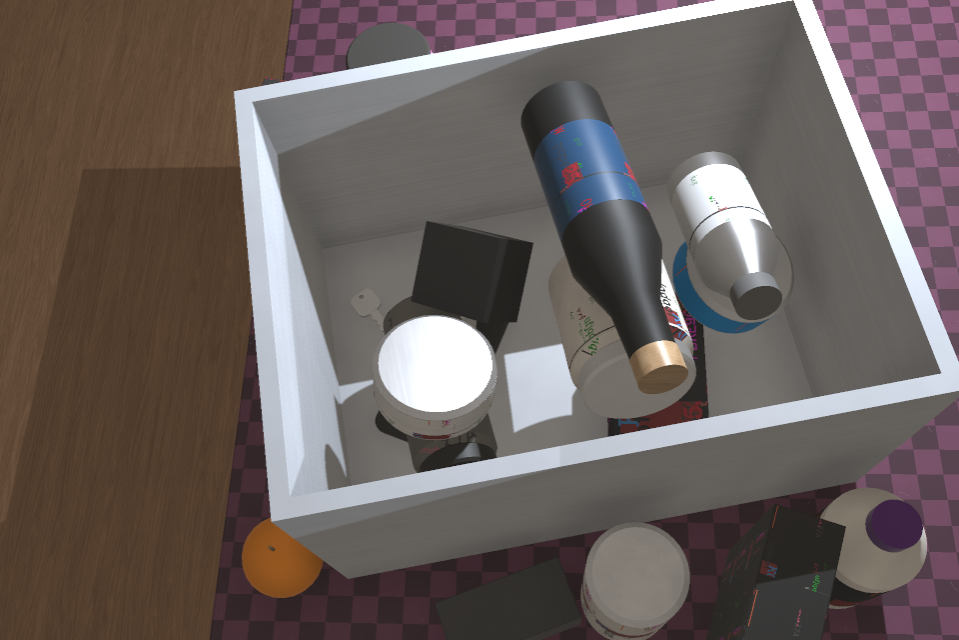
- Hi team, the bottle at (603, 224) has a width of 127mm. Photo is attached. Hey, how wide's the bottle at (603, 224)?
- 127mm wide.
